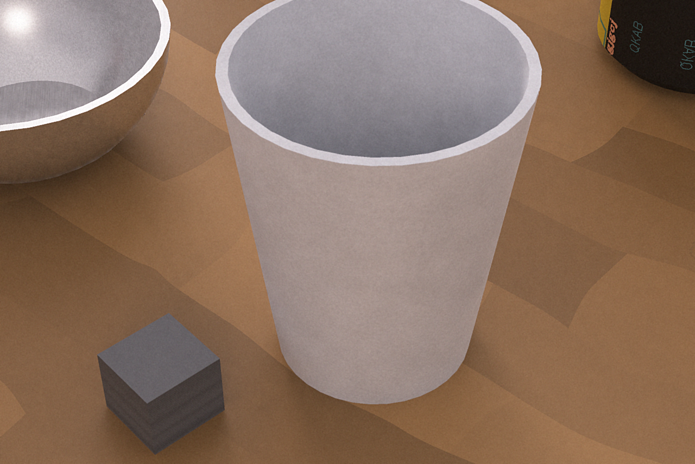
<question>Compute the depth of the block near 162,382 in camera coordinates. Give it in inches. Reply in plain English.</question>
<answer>13 in, roughly.</answer>
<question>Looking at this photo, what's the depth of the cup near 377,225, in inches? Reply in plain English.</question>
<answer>Around 12 in.</answer>
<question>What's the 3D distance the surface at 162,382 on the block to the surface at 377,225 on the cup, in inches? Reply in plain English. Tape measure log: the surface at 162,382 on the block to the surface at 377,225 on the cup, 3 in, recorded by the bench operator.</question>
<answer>I get 3 in.</answer>
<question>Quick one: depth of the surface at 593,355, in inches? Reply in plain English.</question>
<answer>It's 15 in away.</answer>
